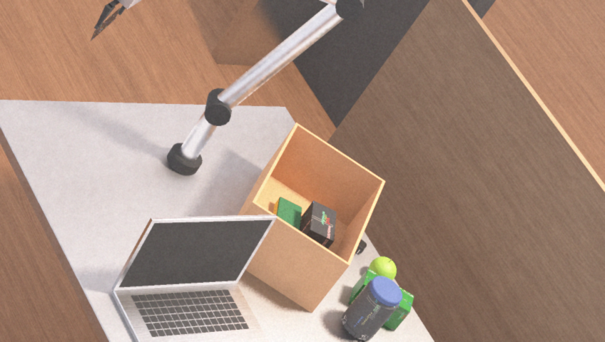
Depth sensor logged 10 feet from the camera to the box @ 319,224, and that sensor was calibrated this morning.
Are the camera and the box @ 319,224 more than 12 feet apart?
nope
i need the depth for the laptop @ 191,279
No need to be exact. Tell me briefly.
The laptop @ 191,279 sits 9 feet from the camera.
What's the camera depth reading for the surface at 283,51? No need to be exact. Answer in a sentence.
The camera sees the surface at 283,51 at a depth of 9 feet.
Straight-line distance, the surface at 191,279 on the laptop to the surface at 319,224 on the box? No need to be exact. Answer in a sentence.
From the surface at 191,279 on the laptop to the surface at 319,224 on the box it is 1 foot.
